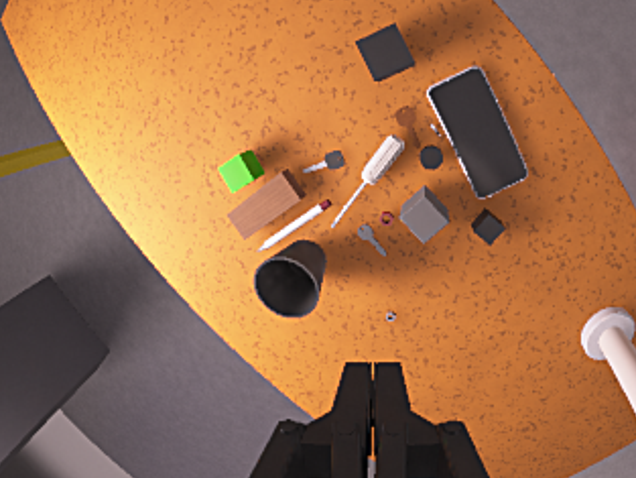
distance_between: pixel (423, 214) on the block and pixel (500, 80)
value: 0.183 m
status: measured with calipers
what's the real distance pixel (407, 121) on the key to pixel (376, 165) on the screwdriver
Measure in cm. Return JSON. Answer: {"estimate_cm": 6.4}
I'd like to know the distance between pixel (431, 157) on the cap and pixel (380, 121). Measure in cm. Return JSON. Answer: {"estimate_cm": 7.5}
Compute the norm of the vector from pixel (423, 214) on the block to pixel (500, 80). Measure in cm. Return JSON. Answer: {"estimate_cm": 18.3}
